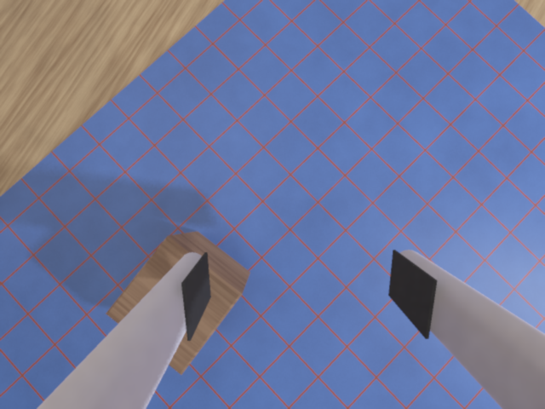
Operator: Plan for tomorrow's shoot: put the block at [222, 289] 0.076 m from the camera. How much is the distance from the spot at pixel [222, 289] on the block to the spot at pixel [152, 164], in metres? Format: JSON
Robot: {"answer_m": 0.108}
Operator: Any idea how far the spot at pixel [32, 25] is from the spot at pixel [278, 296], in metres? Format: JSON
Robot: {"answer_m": 0.275}
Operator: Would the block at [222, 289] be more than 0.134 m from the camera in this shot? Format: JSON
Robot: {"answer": false}
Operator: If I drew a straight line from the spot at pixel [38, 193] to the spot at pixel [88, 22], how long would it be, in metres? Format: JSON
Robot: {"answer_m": 0.135}
